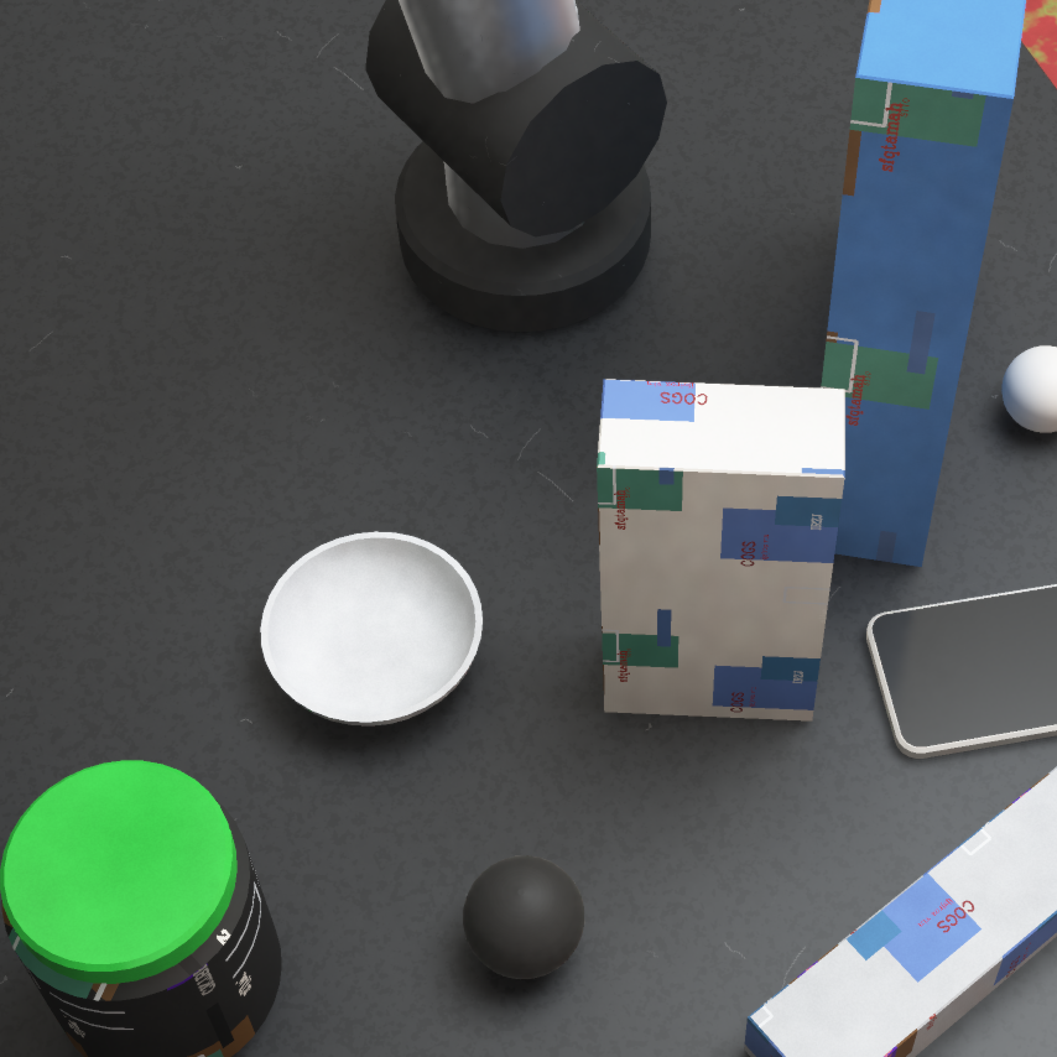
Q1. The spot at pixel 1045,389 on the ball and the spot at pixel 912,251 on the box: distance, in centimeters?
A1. About 20.5 cm, straight-line.

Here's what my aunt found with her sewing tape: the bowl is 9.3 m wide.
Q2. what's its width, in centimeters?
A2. It looks closer to 9.3 cm, so I'd double-check that 9.3 m.

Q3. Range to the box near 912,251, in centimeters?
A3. Around 81.6 cm.

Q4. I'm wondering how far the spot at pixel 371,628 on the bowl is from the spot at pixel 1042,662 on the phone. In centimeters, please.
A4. That's roughly 29 cm.

